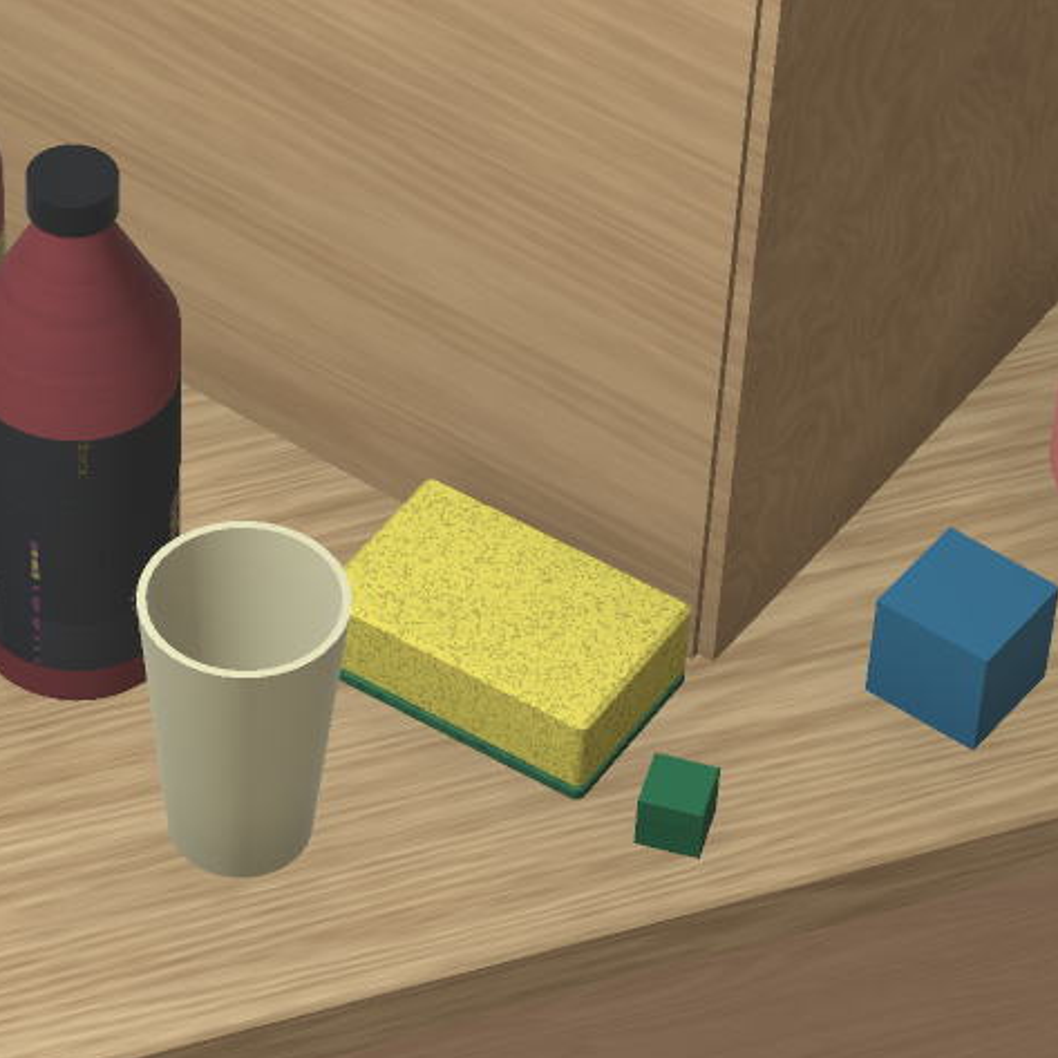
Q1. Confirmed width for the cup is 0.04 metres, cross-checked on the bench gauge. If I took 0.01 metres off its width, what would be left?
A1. 0.03 metres.

